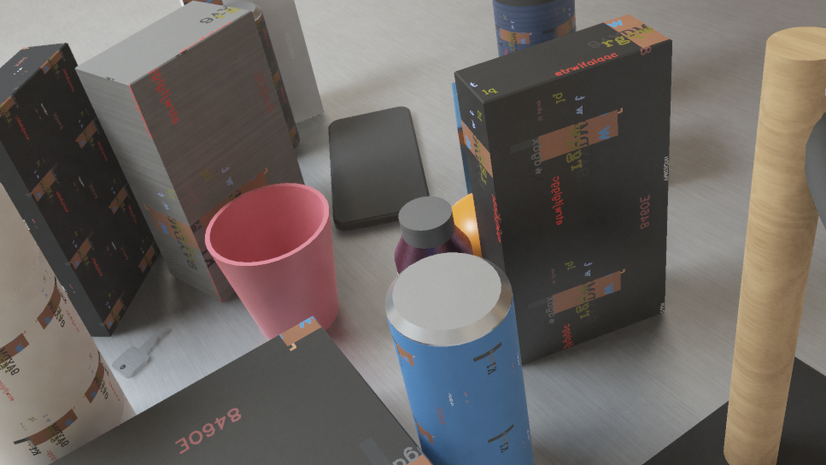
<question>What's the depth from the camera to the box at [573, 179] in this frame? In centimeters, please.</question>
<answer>38.4 cm</answer>
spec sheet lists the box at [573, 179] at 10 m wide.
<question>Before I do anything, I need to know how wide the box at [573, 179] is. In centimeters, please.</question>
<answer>Roughly 10 cm. The 10 m figure must have the wrong number or unit.</answer>
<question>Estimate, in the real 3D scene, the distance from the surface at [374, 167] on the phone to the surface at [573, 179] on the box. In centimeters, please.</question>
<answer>26 cm</answer>
